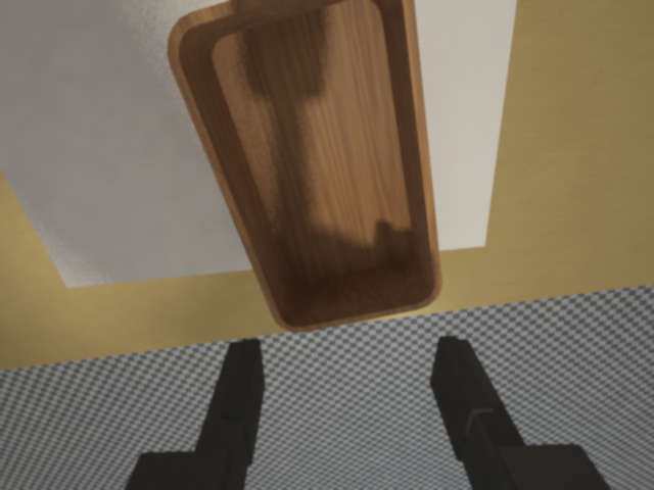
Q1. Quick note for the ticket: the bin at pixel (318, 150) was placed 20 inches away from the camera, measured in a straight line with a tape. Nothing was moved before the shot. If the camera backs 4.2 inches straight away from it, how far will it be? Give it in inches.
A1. 24.2 inches.

